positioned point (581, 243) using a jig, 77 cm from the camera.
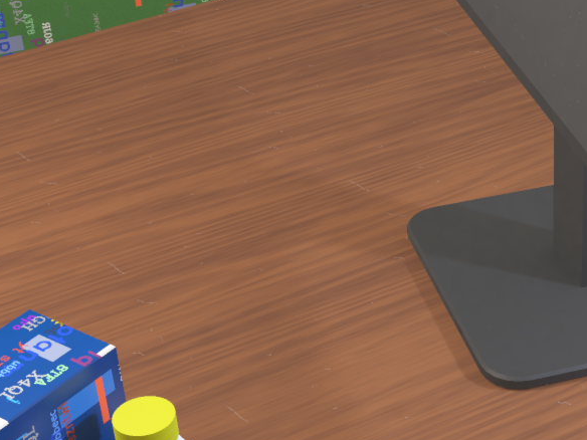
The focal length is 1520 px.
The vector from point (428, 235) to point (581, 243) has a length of 10 cm.
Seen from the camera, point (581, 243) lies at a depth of 77 cm.
